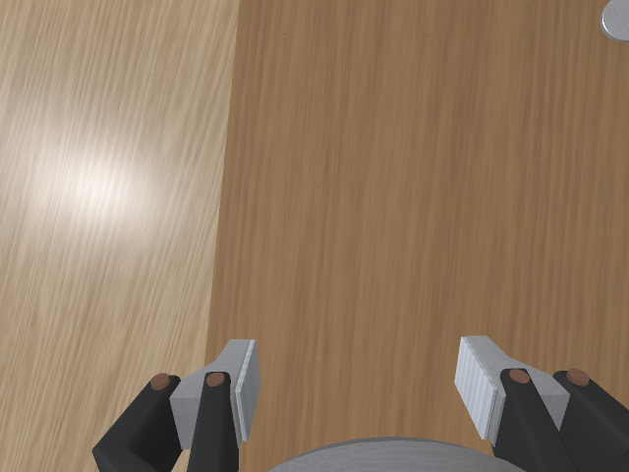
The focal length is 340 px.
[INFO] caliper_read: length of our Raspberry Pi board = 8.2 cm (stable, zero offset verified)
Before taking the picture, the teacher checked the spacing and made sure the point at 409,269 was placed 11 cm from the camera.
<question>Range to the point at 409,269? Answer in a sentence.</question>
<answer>Seen from the camera, the point at 409,269 lies at a depth of 11 cm.</answer>
